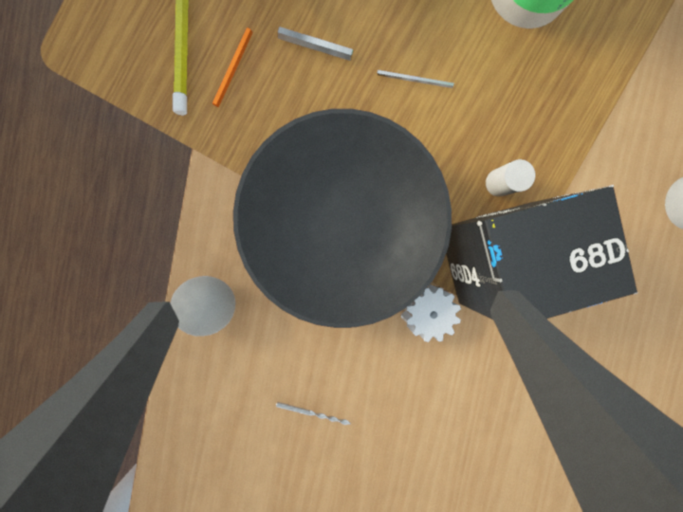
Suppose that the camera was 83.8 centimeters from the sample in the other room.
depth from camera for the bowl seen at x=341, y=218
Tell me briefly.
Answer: Around 22.8 centimeters.
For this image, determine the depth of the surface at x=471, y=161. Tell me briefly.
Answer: About 23.3 centimeters from the camera.
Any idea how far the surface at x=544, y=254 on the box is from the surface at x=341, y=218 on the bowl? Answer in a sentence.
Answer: They're about 13.3 centimeters apart.
